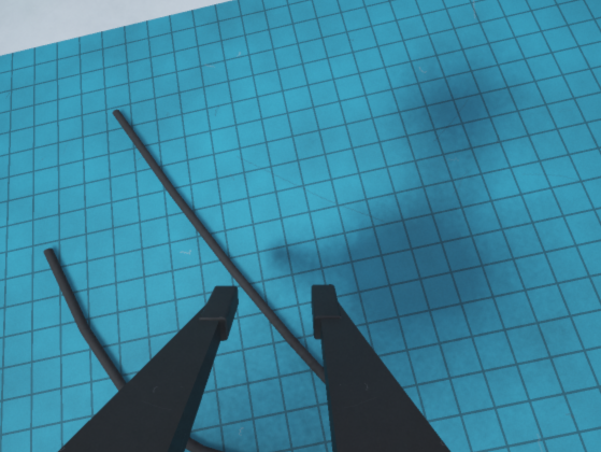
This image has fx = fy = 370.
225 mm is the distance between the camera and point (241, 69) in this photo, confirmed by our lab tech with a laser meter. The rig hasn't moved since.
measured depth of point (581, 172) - 191 mm
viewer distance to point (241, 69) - 225 mm
